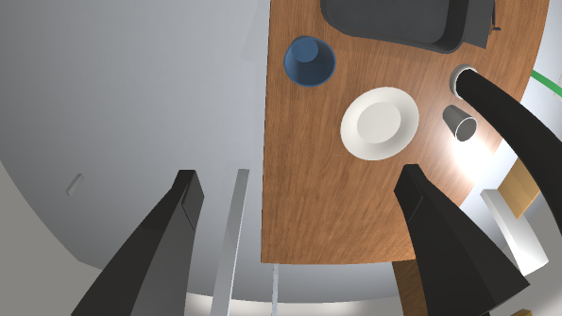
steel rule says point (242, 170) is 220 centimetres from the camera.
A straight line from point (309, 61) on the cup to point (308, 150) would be 29 centimetres long.
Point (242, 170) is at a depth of 220 centimetres.
